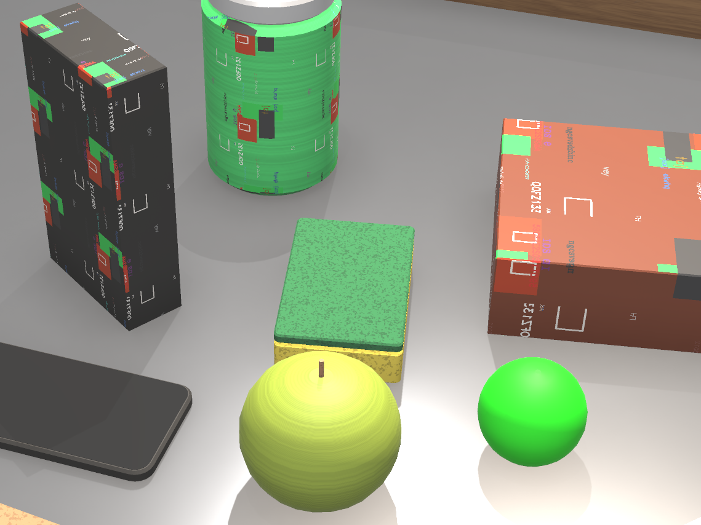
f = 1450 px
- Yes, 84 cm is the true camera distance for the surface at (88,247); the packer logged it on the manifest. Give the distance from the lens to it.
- Measured from the camera, the surface at (88,247) is 84 cm away.
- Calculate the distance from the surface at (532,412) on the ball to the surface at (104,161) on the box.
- Between the surface at (532,412) on the ball and the surface at (104,161) on the box, the distance is 26.2 cm.
